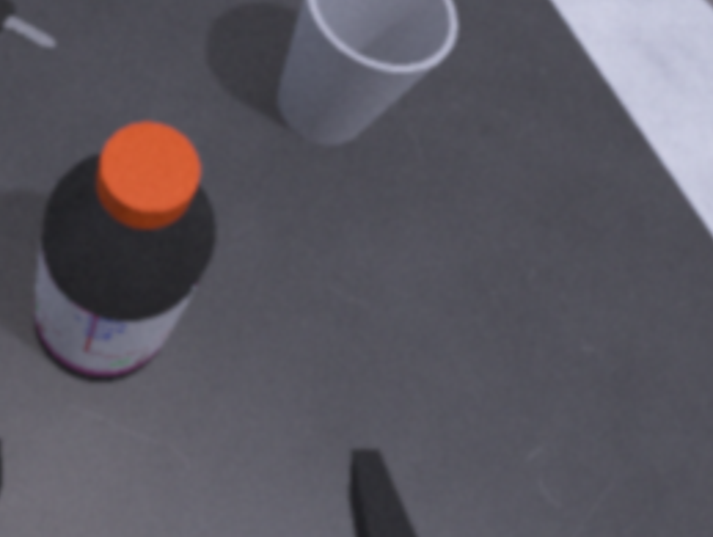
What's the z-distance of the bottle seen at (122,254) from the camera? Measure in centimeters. The camera sees the bottle seen at (122,254) at a depth of 26.2 centimeters.
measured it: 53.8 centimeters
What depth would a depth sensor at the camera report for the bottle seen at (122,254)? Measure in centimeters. Relative to the camera, the bottle seen at (122,254) sits at a depth of 53.8 centimeters.
